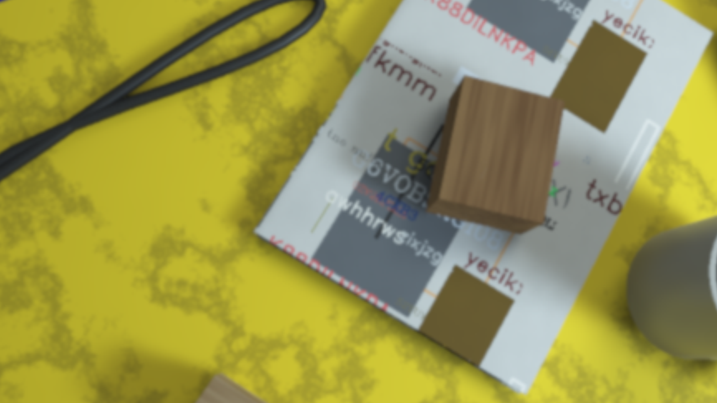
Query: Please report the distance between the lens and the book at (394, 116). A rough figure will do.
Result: ~41 centimetres.
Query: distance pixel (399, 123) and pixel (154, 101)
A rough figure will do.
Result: ~13 centimetres.
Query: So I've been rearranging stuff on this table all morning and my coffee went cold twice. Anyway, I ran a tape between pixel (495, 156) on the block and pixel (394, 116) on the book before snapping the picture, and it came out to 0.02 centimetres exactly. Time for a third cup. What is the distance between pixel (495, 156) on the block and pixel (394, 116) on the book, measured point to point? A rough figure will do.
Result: About 6 centimetres, going by the photo. Is 0.02 centimetres a typo?
